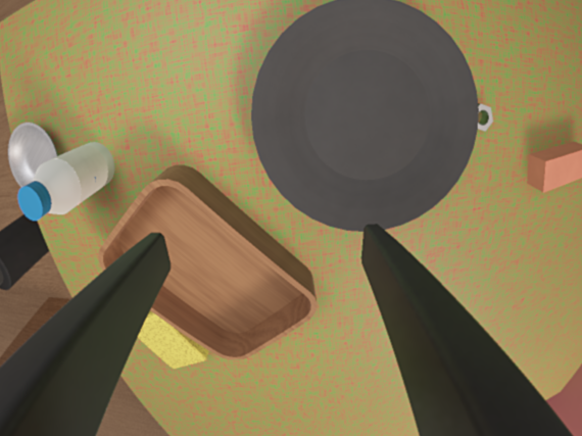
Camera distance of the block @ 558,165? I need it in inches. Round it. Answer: 10
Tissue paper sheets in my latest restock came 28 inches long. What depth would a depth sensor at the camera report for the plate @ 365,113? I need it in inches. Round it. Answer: 10
